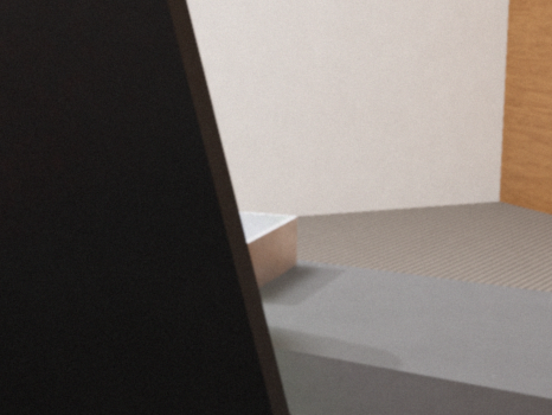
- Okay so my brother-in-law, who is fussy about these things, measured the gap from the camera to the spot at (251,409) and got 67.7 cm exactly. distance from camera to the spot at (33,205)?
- The spot at (33,205) is at a depth of 68.1 cm.
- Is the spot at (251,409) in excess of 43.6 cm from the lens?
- Yes.
